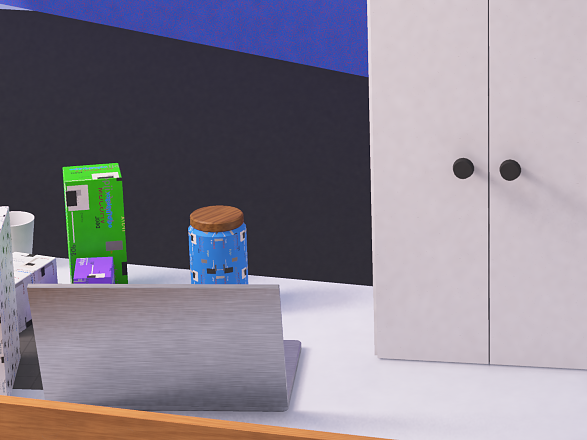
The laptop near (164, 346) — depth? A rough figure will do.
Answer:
About 277 cm.
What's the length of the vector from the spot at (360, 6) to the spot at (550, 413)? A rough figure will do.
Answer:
About 433 cm.
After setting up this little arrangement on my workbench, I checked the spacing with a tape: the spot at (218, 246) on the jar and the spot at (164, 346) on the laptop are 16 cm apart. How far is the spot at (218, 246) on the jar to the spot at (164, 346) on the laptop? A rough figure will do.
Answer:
16 cm.
